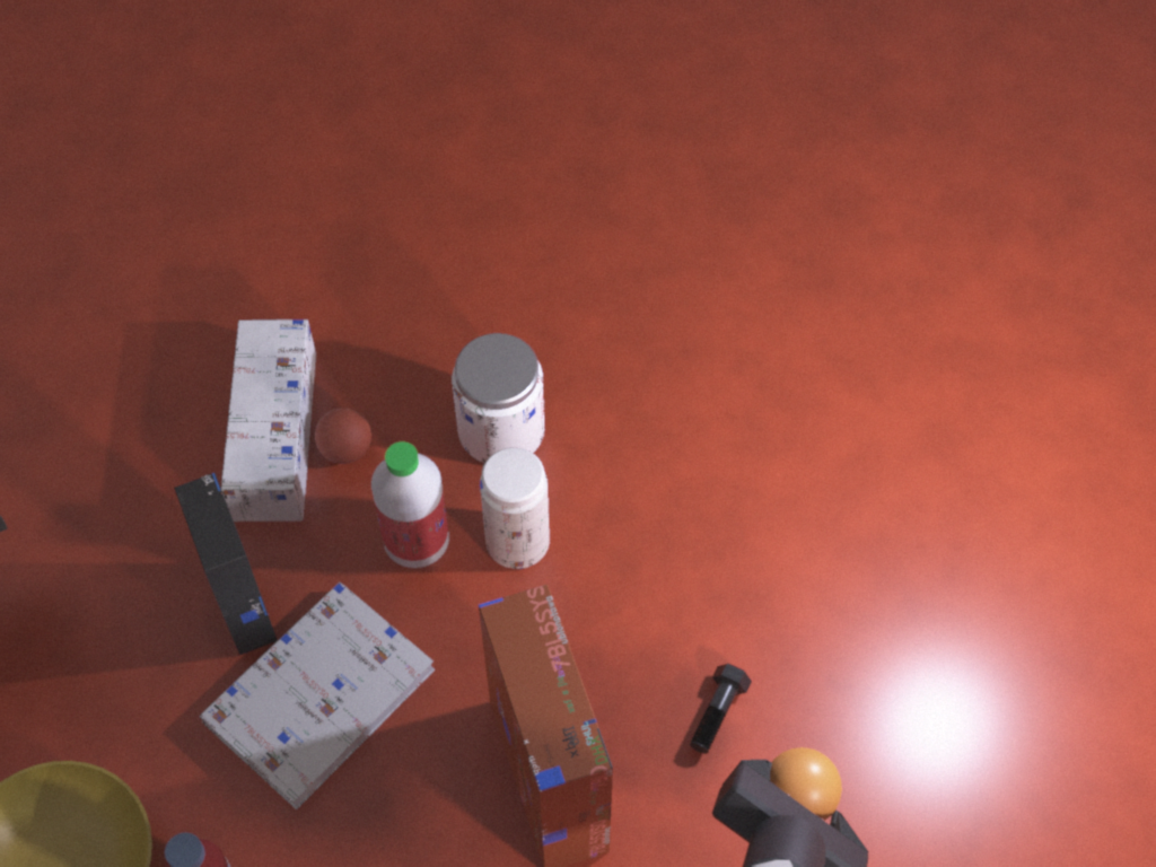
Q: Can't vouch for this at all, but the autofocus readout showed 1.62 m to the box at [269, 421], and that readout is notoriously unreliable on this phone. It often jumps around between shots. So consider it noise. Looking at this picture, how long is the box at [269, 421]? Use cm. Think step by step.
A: Depth ≈ 181.0 cm
Opposite edges: (261, 520), (276, 321)
Size in the image = √((276 − 261)² + (520 − 321)²) = 200 px
Focal length ≈ 1790 px
Physical size = depth × size in the image / focal length = 181.0 × 200 / 1790 = 20.2 cm
